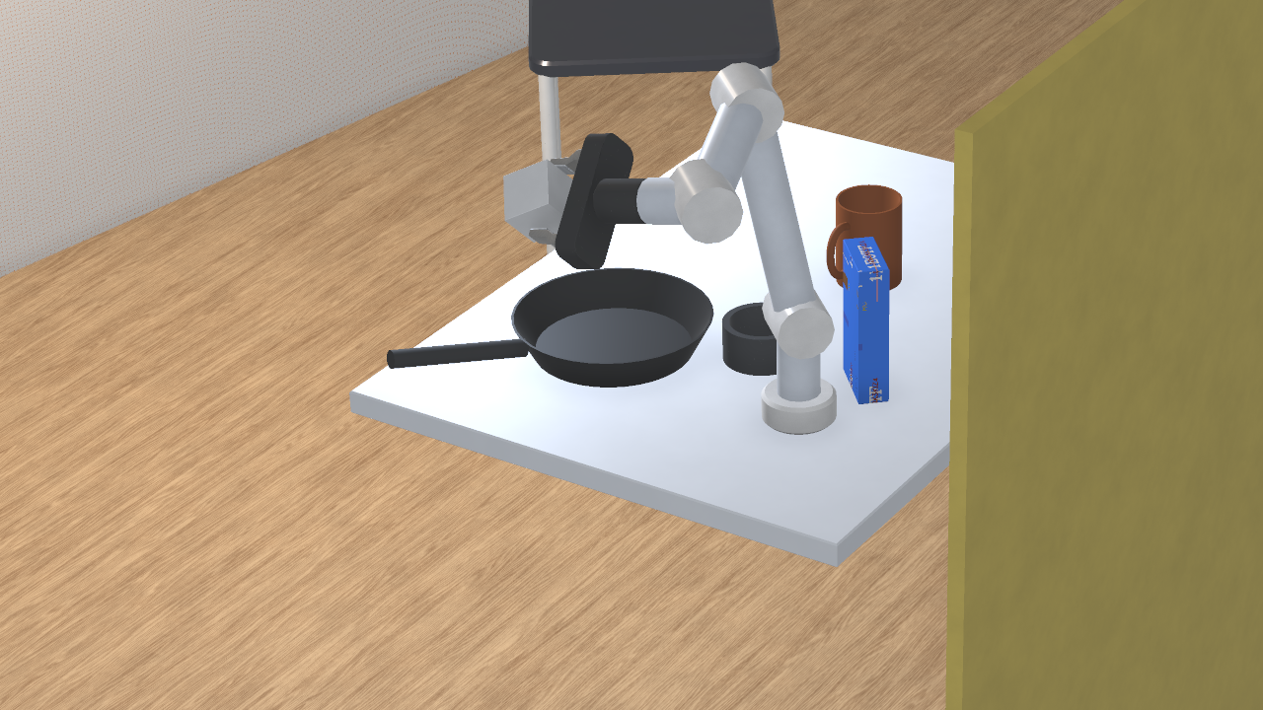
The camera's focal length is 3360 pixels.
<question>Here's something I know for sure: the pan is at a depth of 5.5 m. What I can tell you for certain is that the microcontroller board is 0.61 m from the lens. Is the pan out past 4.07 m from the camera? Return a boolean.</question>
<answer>True</answer>
